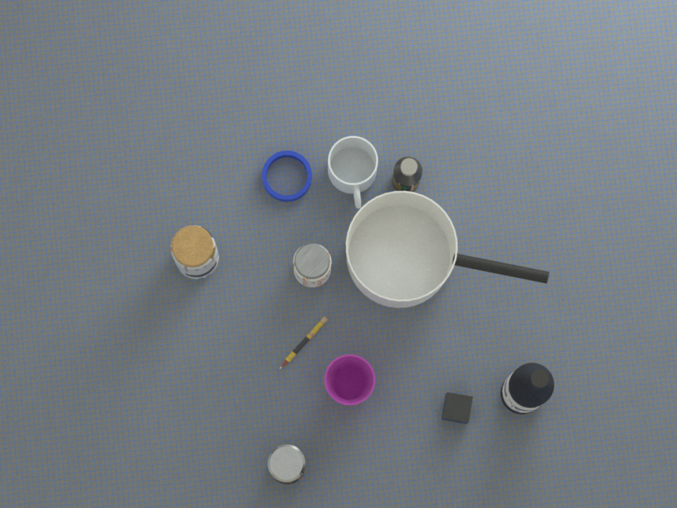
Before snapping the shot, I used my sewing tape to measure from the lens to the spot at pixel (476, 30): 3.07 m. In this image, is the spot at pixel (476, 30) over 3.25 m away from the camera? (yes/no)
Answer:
No.
